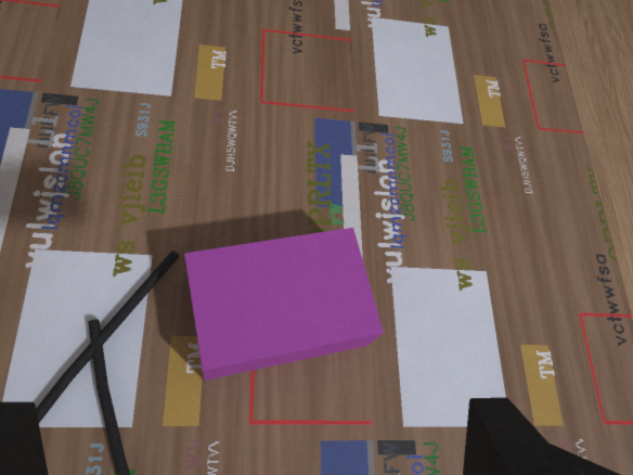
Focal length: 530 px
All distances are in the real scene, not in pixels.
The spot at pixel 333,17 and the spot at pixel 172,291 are 0.188 m apart.
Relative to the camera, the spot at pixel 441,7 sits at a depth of 0.331 m.
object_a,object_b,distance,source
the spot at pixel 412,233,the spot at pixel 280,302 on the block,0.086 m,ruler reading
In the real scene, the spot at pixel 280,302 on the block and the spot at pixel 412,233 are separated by 0.086 m, point to point.
